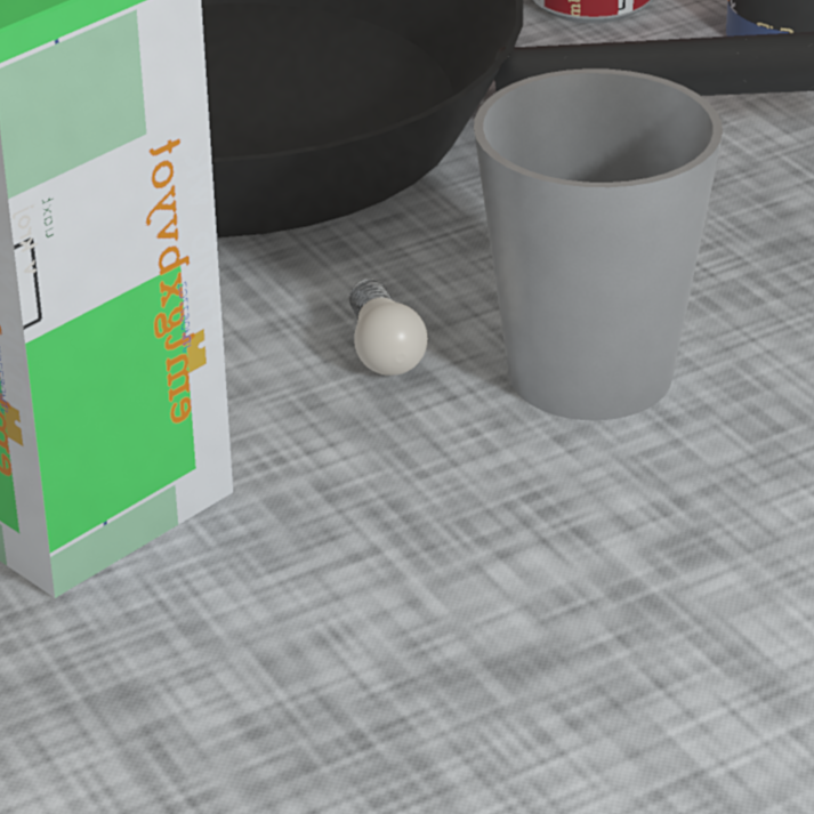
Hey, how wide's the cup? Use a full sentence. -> The cup measures 6.8 cm across.
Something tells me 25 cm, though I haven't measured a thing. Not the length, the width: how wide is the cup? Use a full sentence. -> For the cup, the width is 6.8 cm.
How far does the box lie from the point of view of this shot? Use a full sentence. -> The box sits 70.7 cm from the camera.
